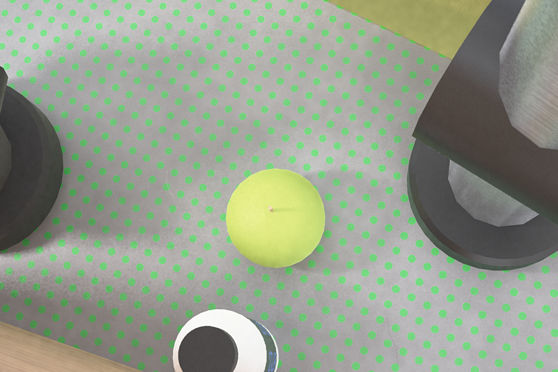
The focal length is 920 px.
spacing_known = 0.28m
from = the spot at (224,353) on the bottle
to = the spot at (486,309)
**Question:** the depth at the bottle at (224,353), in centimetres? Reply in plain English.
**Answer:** The distance between the lens and the bottle at (224,353) is 64.6 cm.

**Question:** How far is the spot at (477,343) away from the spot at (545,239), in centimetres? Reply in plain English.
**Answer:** The direct distance between the spot at (477,343) and the spot at (545,239) works out to 11.2 cm.

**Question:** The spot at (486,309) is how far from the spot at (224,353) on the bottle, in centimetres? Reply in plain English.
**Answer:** The distance from the spot at (224,353) on the bottle to the spot at (486,309) is 28 cm.

